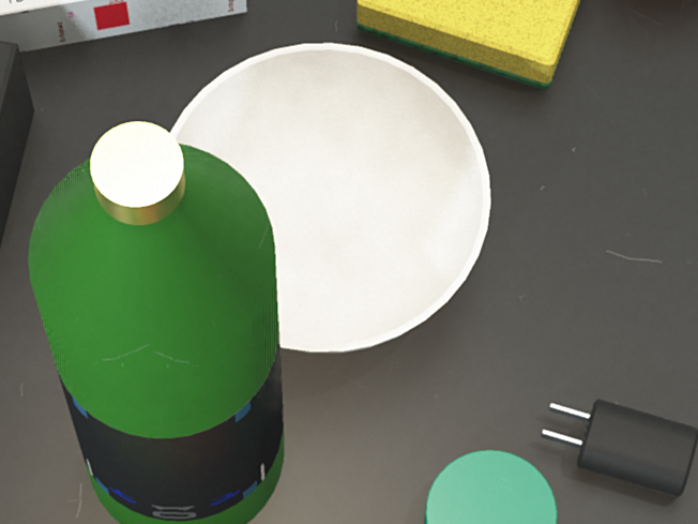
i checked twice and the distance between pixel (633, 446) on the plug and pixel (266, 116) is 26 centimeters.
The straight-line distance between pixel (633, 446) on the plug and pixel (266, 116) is 26 centimeters.
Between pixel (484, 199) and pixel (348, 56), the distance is 10.8 centimeters.
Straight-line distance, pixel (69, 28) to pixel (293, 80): 13 centimeters.
